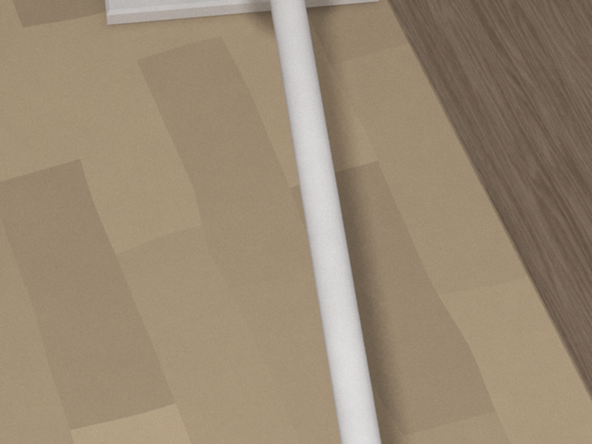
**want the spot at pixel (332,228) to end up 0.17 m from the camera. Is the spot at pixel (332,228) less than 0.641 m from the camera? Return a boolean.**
false

